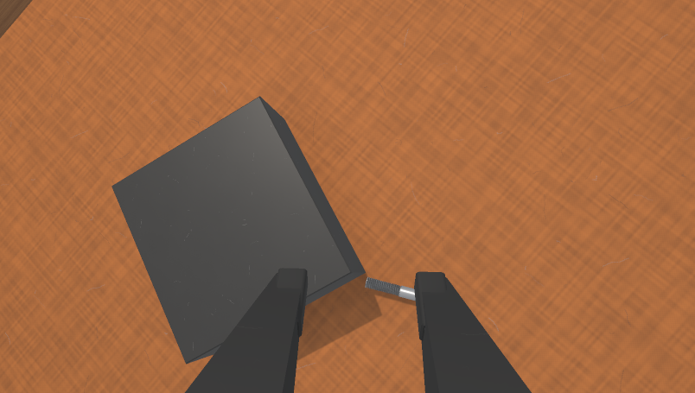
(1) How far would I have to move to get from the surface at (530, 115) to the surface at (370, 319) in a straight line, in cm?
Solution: The vector from the surface at (530, 115) to the surface at (370, 319) has a length of 18.3 cm.
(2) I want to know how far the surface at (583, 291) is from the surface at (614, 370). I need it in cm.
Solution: In the real scene, the surface at (583, 291) and the surface at (614, 370) are separated by 5.1 cm, point to point.
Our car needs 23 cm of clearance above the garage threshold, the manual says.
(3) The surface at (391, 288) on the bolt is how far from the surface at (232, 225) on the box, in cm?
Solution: Going straight from the surface at (232, 225) on the box to the surface at (391, 288) on the bolt covers 11.6 cm.
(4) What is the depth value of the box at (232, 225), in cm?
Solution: Seen from the camera, the box at (232, 225) lies at a depth of 32.7 cm.
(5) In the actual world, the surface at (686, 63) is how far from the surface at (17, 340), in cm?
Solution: Taking depth into account, the surface at (686, 63) and the surface at (17, 340) are 54.5 cm apart.
